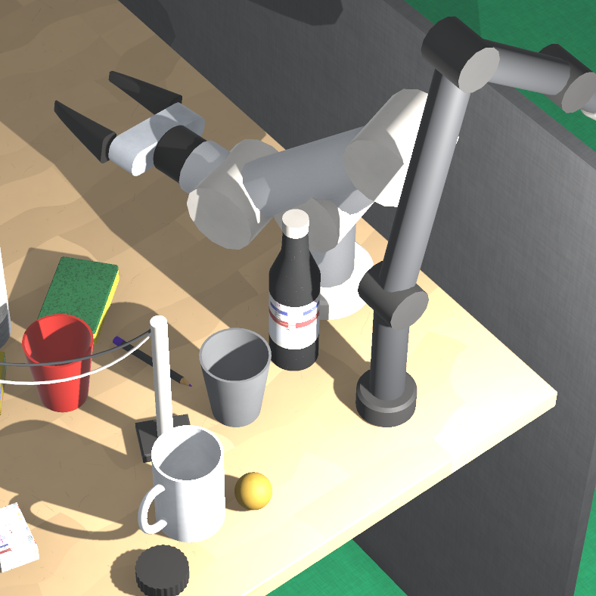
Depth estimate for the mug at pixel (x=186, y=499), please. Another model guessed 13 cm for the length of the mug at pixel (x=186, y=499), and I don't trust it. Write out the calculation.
Real size ≈ 13.0 cm
Edge pixels: (176, 539), (200, 427)
Size in pixels = √((200 − 176)² + (539 − 427)²) = 115 px
Focal length ≈ 2030 px
Distance from the camera = focal length × real size / size in pixels = 2030 × 13.0 / 115 = 229.5 cm
